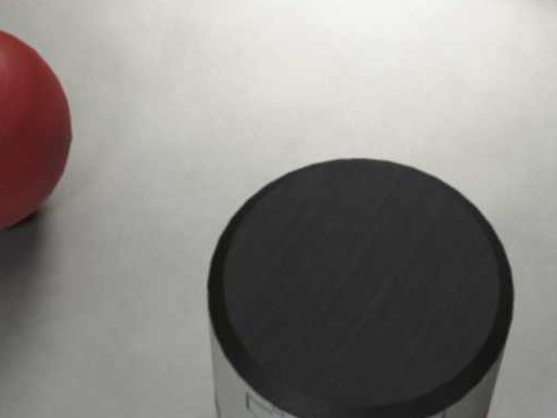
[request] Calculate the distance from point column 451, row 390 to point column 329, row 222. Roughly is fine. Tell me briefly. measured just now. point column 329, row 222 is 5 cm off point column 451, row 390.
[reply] Straight line: 5 cm.
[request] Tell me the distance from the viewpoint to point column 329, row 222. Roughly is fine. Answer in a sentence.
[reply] The depth is 40 cm.
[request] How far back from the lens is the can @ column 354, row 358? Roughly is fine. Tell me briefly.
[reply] 39 cm.
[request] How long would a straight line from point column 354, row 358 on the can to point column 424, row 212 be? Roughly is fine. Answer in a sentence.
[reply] It comes to 4 cm.
